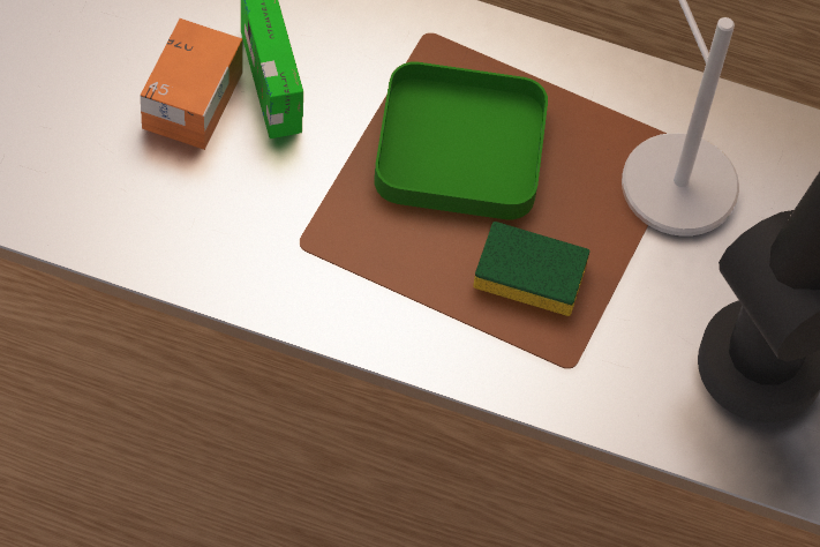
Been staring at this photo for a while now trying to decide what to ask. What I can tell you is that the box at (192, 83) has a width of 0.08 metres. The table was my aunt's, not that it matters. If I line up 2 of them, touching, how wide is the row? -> 0.16 metres
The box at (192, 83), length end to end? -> 0.11 metres
